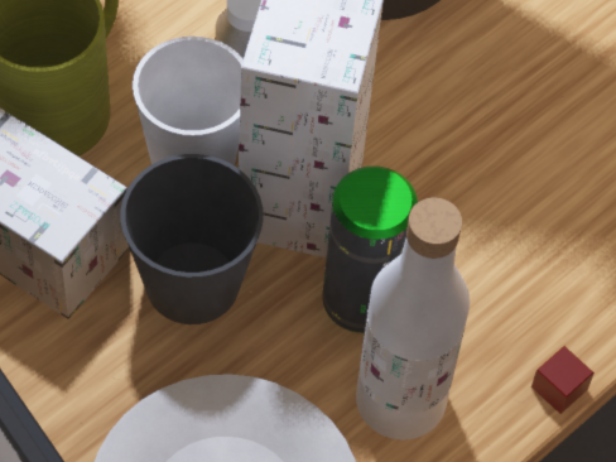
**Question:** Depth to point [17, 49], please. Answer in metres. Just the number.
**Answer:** 1.45

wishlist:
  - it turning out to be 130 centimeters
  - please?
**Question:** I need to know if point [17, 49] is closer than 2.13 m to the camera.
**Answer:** yep

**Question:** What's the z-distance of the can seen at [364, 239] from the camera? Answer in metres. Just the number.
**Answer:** 1.28

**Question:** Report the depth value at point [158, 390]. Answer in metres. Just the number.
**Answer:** 1.34

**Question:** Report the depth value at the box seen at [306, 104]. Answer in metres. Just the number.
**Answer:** 1.26

